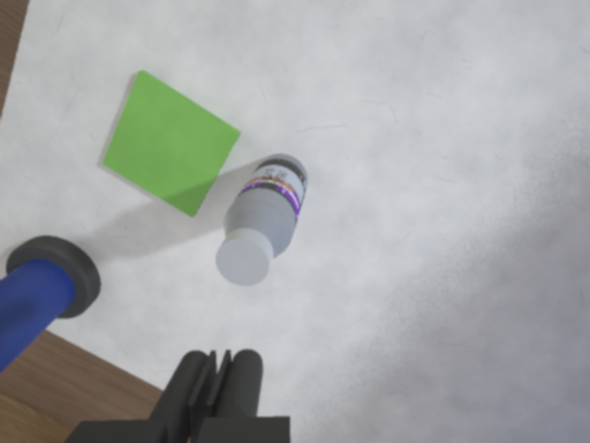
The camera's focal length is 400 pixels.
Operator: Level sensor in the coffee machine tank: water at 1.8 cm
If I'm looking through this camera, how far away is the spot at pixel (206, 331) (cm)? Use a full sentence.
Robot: Relative to the camera, the spot at pixel (206, 331) sits at a depth of 43 cm.
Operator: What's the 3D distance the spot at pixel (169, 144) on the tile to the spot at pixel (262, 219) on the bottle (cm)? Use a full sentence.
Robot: The straight-line distance between the spot at pixel (169, 144) on the tile and the spot at pixel (262, 219) on the bottle is 14.7 cm.
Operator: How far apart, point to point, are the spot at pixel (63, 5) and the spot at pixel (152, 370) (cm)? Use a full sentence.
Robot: The straight-line distance between the spot at pixel (63, 5) and the spot at pixel (152, 370) is 37.1 cm.
